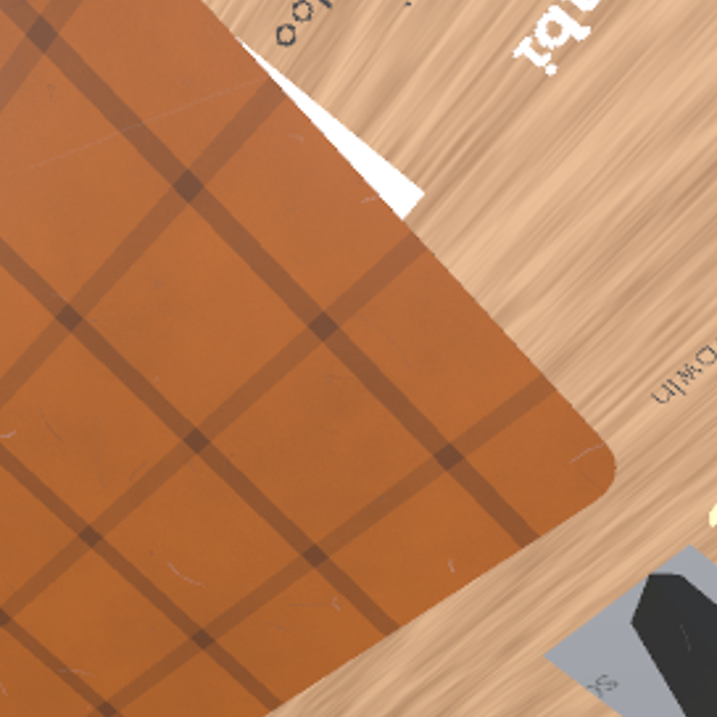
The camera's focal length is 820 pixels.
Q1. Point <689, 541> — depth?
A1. 21.9cm

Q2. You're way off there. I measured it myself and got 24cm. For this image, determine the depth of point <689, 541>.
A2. 24cm

